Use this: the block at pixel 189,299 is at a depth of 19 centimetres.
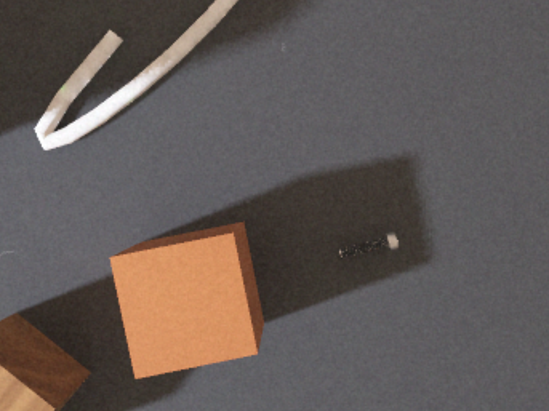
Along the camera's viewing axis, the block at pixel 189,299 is 19 centimetres out.
